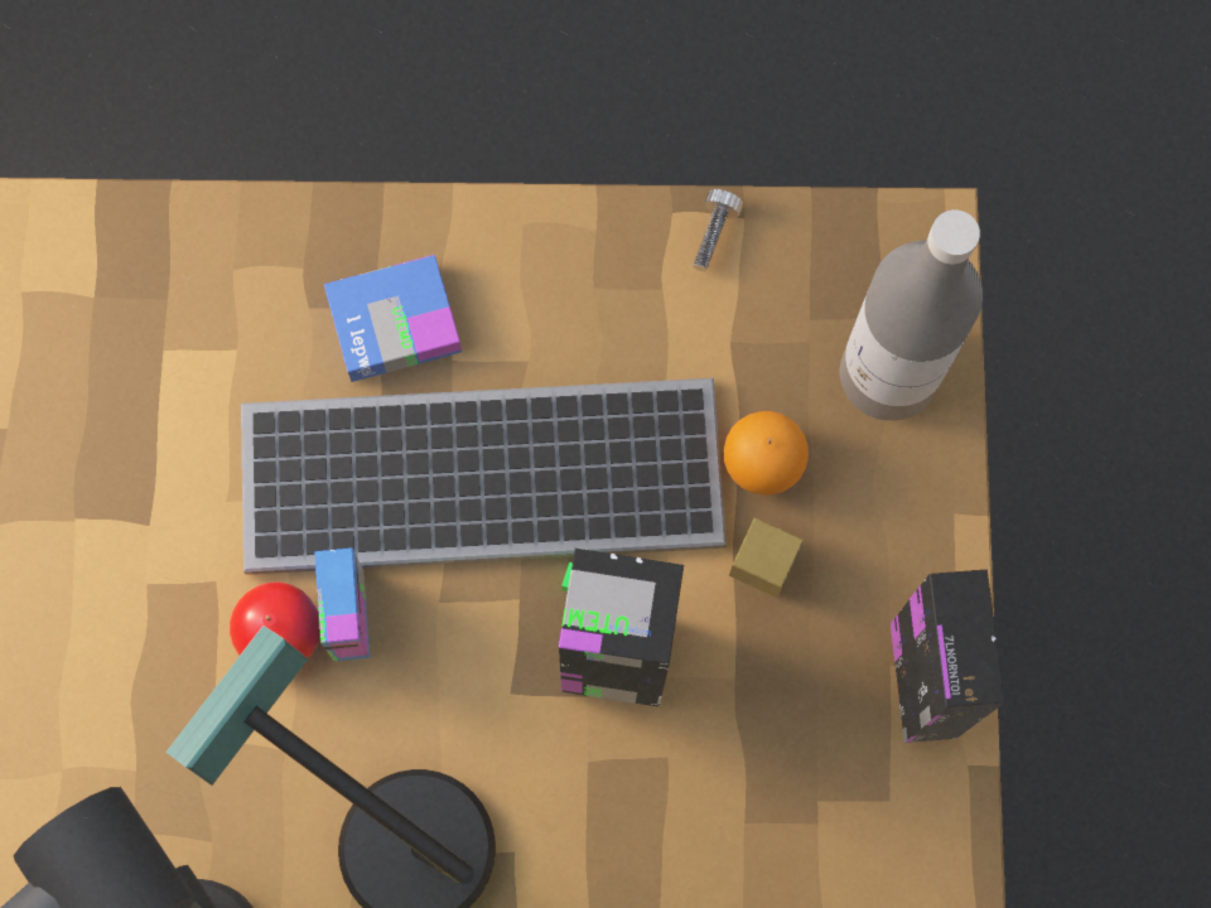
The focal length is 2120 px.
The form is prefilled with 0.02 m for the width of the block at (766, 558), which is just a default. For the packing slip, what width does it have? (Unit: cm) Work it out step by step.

Depth ~ 154.1 cm
Endpoints: (740, 546), (790, 568)
Apparent size = sqrt((790 - 740)**2 + (568 - 546)**2) = 55 px
Physical size = depth * apparent size / focal length = 154.1 * 55 / 2120 = 4.0 cm
